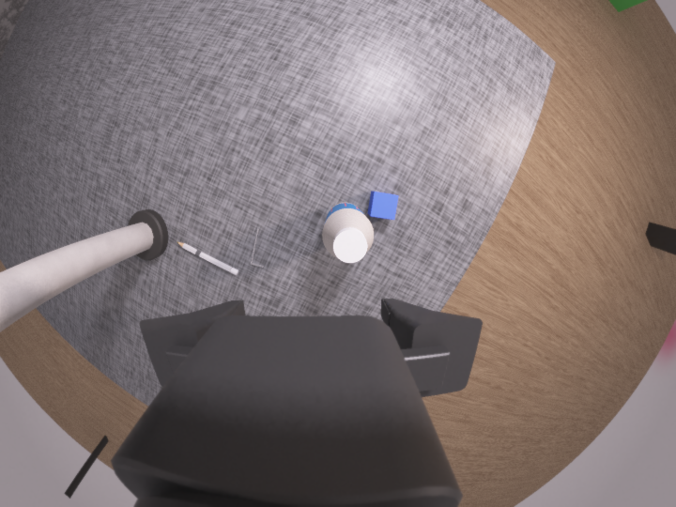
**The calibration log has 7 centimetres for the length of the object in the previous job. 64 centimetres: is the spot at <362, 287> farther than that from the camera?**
no

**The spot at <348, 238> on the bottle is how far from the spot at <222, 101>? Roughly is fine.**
Around 31 centimetres.

